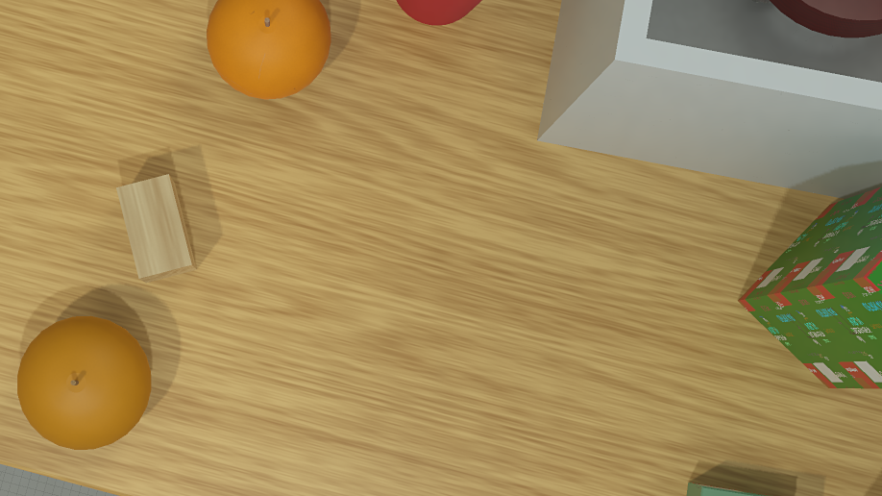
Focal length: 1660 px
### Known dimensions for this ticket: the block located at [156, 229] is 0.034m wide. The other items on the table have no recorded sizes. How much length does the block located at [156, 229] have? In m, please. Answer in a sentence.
The longest visible dimension of the block located at [156, 229] is 0.058m.

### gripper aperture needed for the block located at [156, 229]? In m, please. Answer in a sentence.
The true width of the block located at [156, 229] is 0.034m.

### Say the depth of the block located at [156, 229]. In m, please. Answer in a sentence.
The range from the camera to the block located at [156, 229] is 0.981m.

